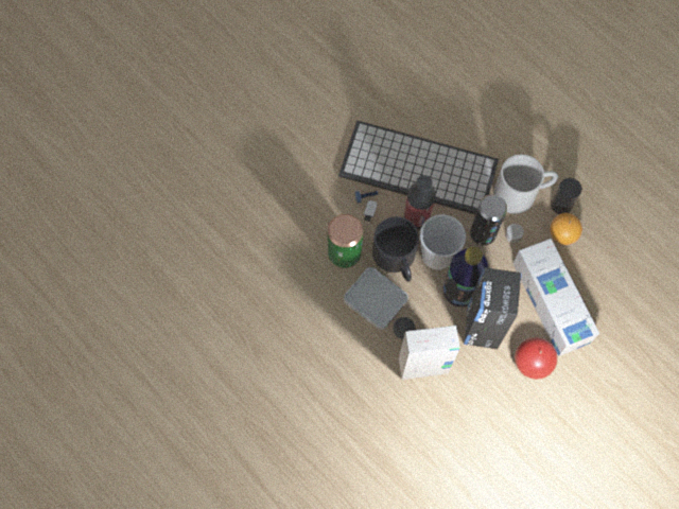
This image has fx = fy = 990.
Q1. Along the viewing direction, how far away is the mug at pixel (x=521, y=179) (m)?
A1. about 1.99 m

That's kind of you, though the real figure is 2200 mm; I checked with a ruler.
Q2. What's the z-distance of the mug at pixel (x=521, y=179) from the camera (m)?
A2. 2.2 m

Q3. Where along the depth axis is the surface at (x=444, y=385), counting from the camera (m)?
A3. about 2.03 m

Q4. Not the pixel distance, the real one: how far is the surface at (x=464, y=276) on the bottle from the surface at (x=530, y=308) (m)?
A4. about 0.23 m

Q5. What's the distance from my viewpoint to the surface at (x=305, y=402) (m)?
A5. about 2.02 m

